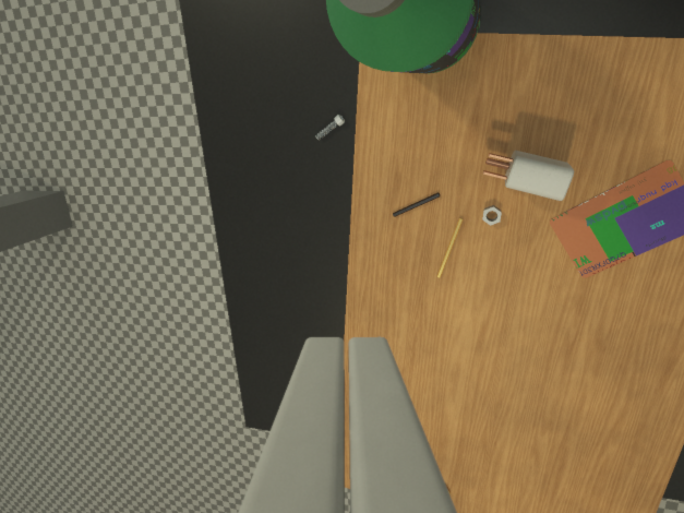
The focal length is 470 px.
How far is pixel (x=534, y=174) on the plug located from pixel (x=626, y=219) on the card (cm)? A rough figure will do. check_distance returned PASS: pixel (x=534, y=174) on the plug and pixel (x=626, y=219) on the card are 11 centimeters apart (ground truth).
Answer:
11 centimeters
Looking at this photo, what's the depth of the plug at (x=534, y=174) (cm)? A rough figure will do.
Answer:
40 centimeters from the camera.
